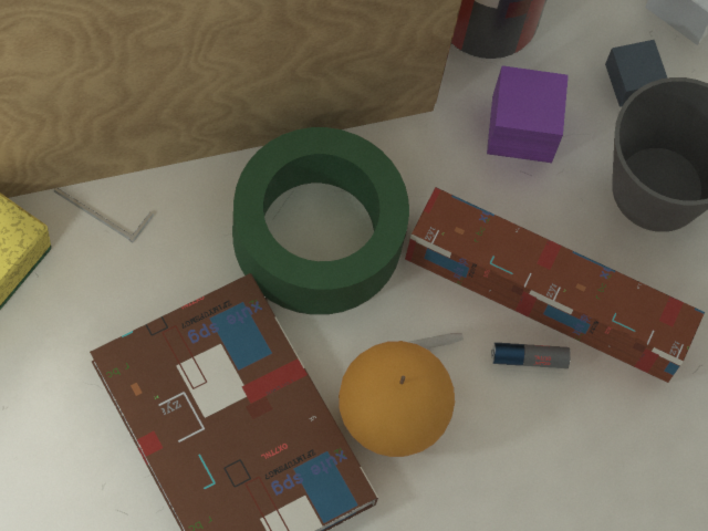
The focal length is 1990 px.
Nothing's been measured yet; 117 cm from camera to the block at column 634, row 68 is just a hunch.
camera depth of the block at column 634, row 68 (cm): 137
